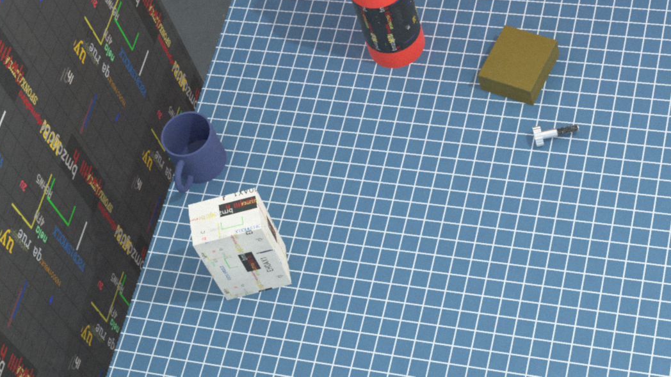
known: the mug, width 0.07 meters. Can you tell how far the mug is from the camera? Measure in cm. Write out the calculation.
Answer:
Actual size: about 7.0 cm (given)
Opposite edges: (170, 158), (217, 136)
Size in pixels = sqrt((217 - 170)^2 + (158 - 136)^2) = 52 px
Focal length: about 1510 px
Distance = focal length * actual size / size in pixels = 1510 * 7.0 / 52 = 203.3 cm
